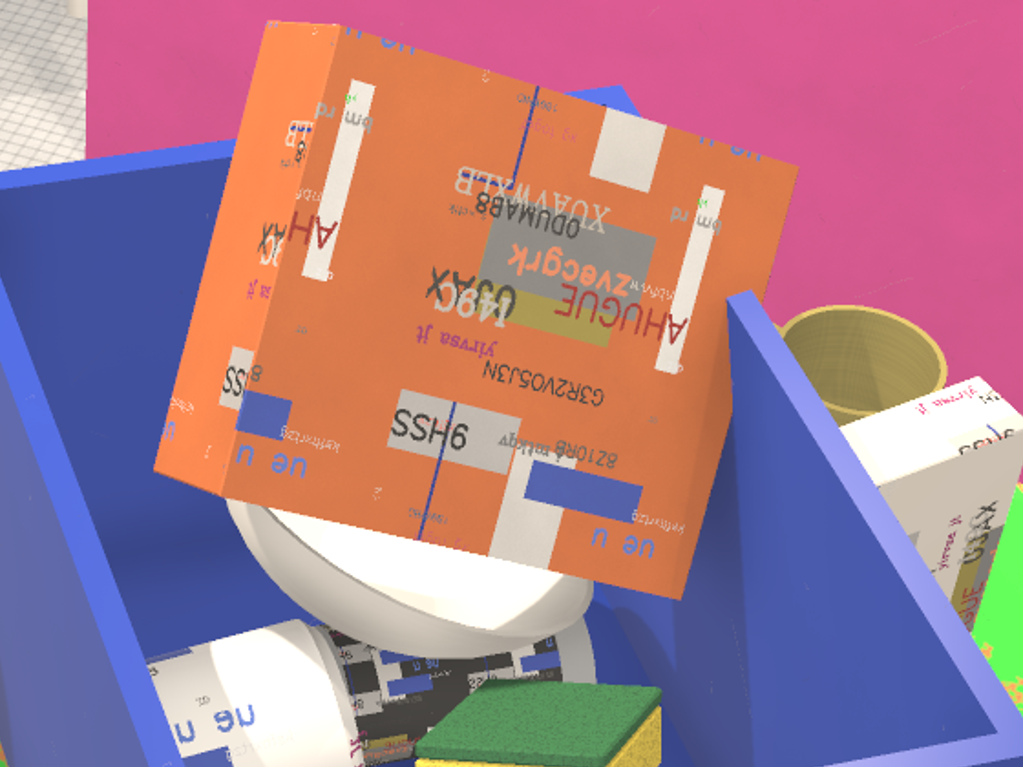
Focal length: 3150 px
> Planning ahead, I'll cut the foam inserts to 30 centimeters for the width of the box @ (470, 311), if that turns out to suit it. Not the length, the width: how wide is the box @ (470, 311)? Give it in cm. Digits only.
21.8
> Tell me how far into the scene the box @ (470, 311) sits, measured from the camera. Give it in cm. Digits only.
120.1
